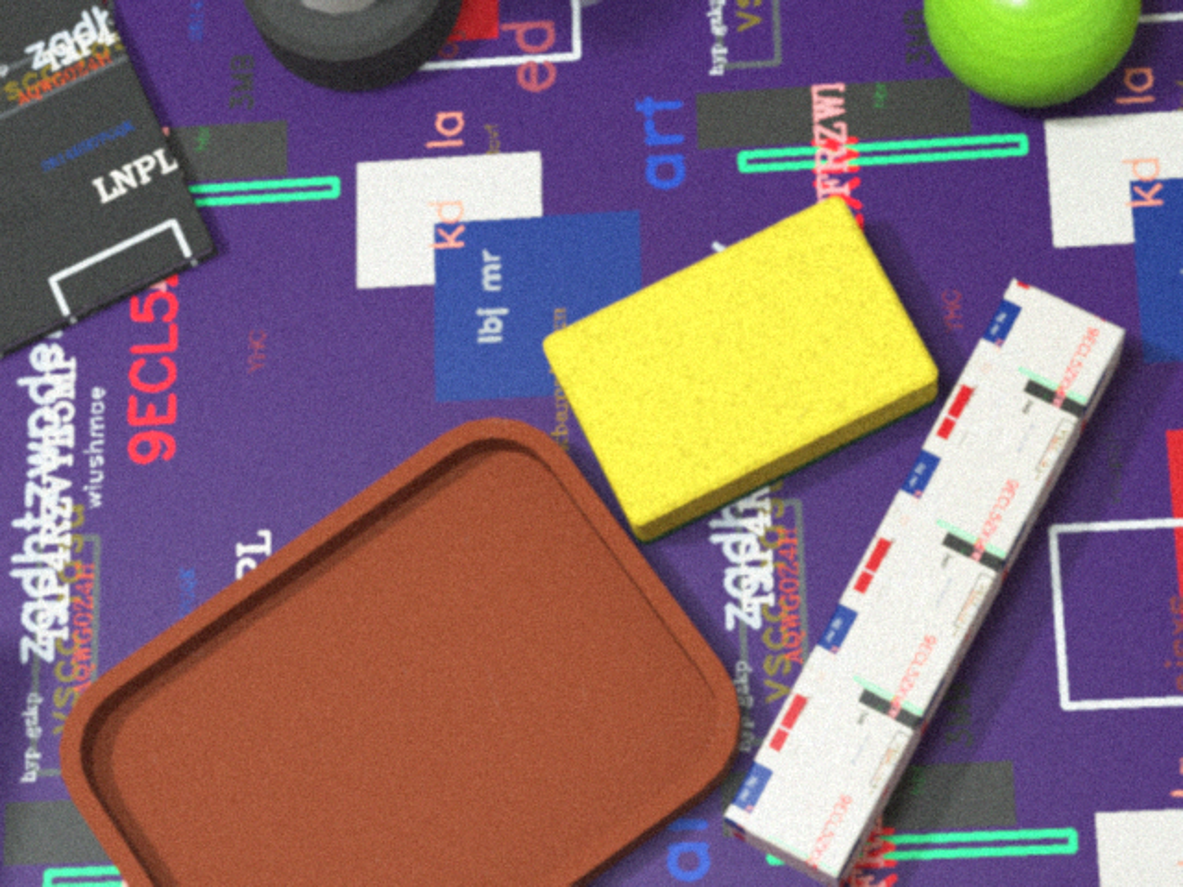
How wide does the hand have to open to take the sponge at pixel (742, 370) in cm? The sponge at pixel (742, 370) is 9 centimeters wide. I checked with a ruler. 9
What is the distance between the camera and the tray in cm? 113.8
